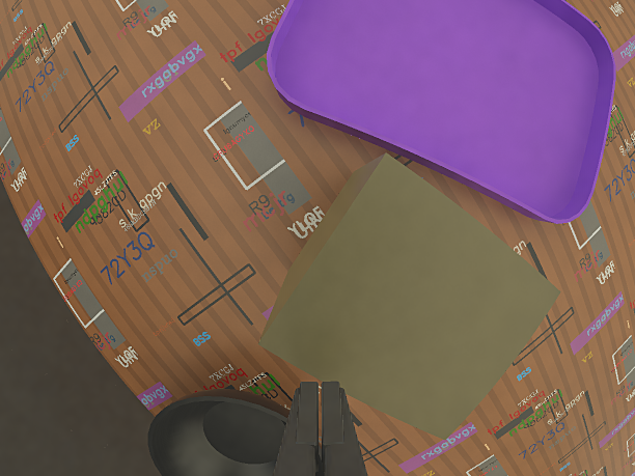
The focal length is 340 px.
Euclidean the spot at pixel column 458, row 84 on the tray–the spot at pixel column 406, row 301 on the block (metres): 0.14
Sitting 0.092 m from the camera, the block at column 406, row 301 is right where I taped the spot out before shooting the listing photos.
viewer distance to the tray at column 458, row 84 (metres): 0.168
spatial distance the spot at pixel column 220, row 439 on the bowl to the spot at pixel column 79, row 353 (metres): 0.313
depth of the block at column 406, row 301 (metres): 0.092
